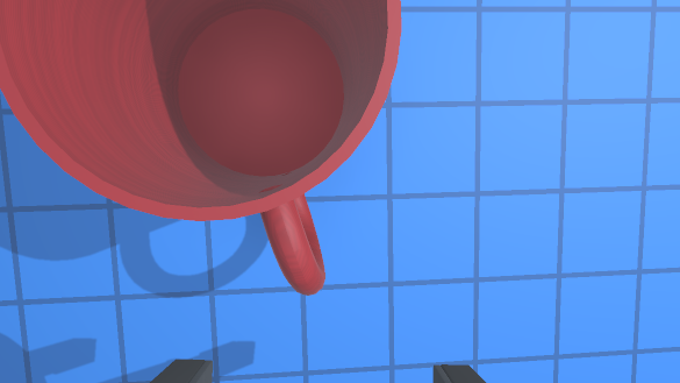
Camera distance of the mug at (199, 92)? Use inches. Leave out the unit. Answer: 7.5
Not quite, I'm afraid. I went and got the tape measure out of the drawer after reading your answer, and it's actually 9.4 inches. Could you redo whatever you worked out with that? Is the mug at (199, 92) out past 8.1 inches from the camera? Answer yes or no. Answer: Yes.
